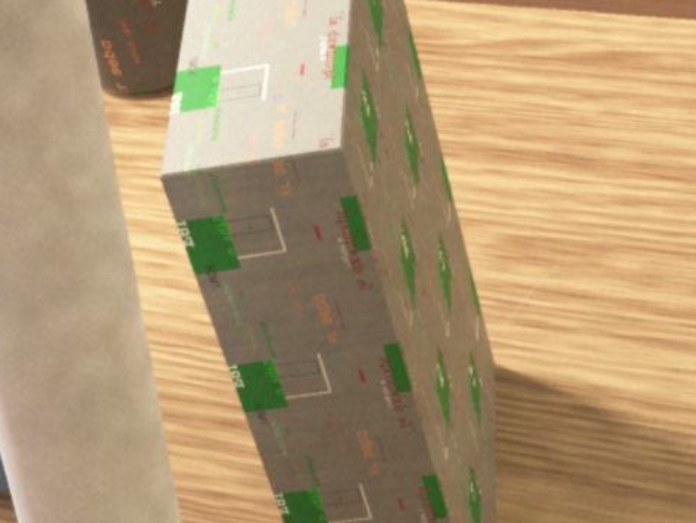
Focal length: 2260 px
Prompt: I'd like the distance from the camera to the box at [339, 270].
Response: 0.693 m

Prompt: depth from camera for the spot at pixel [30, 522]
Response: 0.596 m

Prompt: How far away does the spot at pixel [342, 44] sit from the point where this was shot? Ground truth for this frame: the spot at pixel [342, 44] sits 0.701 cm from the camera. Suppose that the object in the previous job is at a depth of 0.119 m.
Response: About 0.701 m, going by the photo. Is 0.701 cm a typo?

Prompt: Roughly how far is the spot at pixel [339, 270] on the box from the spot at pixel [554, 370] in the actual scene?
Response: 0.272 m

